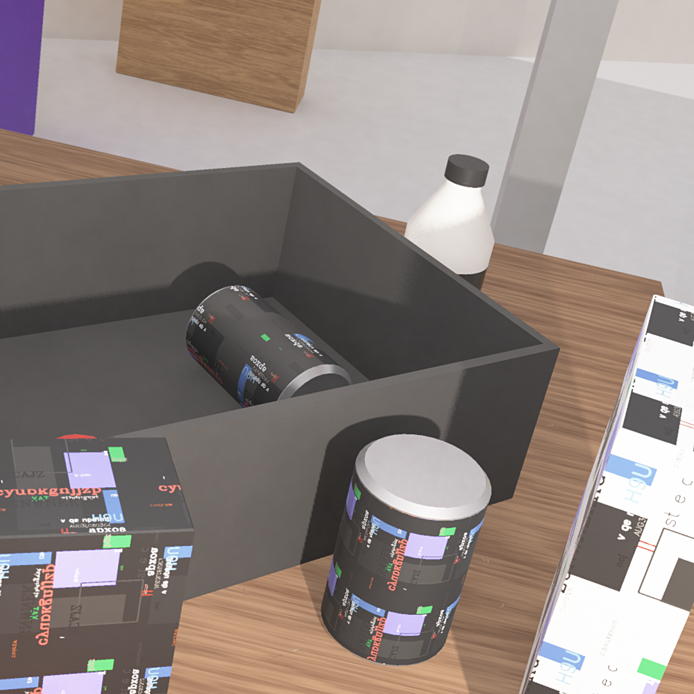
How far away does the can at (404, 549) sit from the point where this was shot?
about 64.4 cm
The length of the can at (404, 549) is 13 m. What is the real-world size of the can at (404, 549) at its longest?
13 m can't be right. It looks like about 12.6 cm.
